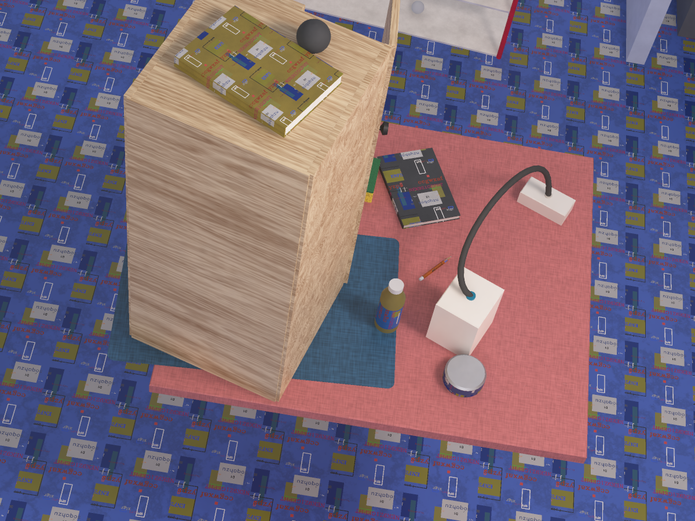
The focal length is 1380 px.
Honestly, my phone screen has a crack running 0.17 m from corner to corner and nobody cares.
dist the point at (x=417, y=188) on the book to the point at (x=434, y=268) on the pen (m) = 0.21
